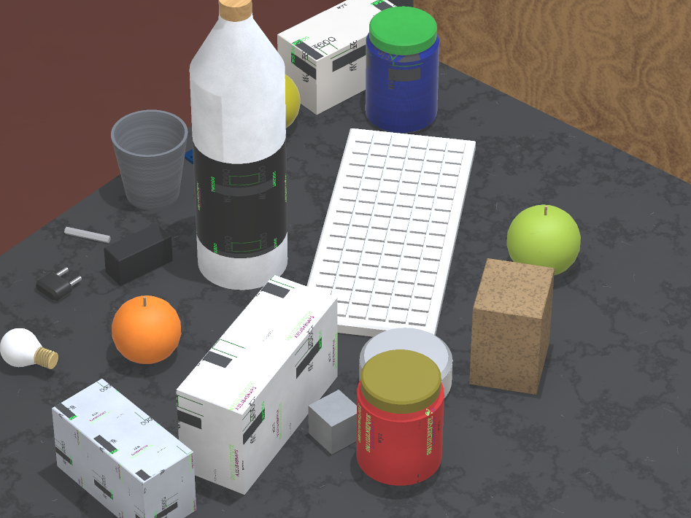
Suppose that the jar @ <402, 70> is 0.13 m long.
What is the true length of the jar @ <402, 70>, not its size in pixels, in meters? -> 0.13
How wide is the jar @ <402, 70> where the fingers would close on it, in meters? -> 0.07
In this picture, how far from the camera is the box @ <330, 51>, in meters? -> 2.7
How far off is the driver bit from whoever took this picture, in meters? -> 2.58
